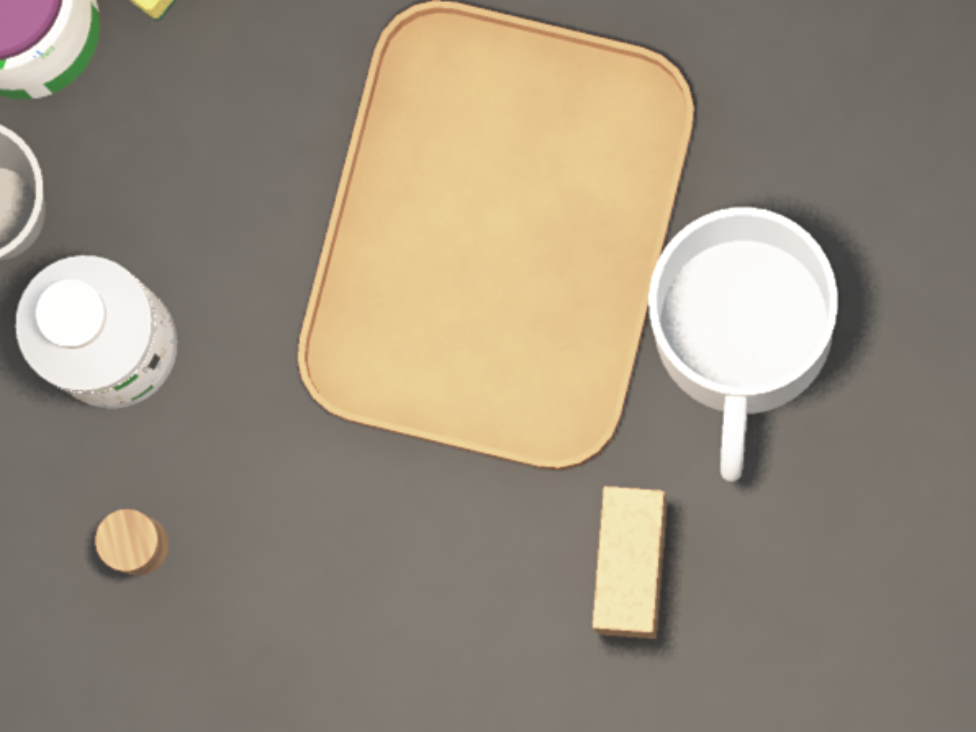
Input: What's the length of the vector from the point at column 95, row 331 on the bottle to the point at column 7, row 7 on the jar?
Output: 0.16 m
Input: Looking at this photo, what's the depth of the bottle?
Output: 2.12 m
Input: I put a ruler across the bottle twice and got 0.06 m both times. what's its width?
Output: 0.06 m
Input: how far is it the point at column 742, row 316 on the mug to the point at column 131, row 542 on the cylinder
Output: 0.31 m
